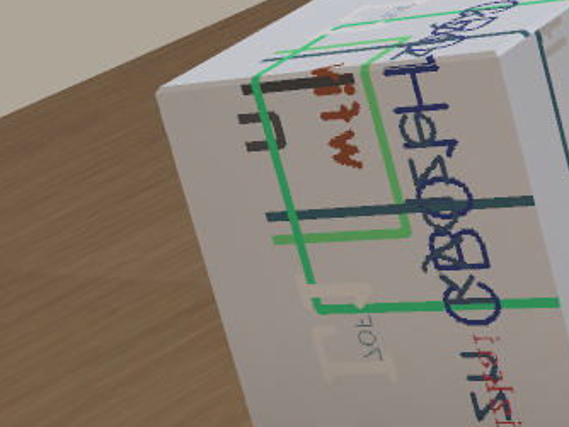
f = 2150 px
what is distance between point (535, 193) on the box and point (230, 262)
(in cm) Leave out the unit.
5.7
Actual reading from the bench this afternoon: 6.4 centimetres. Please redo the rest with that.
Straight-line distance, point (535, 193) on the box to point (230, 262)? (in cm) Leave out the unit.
6.4
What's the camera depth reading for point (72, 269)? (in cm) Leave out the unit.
441.1
